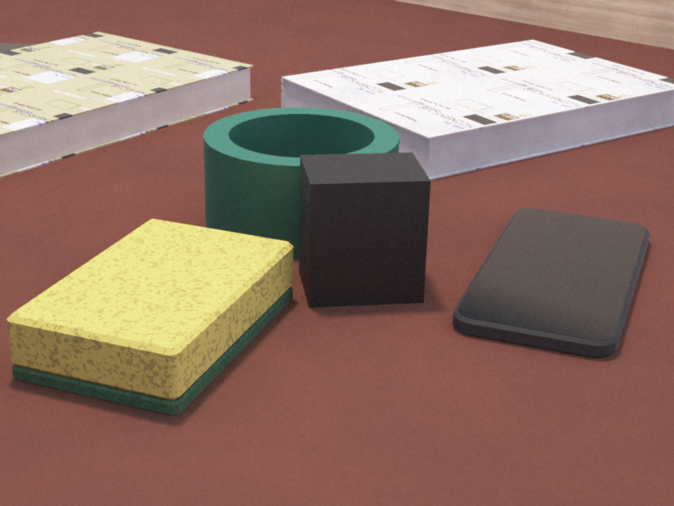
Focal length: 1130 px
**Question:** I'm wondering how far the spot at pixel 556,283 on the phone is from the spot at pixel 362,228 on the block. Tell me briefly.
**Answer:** Roughly 9.5 cm in a straight line.

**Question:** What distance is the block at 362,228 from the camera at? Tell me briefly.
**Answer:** Depth: 49.8 cm.

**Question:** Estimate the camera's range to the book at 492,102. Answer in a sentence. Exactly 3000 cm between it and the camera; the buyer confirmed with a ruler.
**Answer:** Roughly 73.2 cm. The 3000 cm figure must have the wrong number or unit.

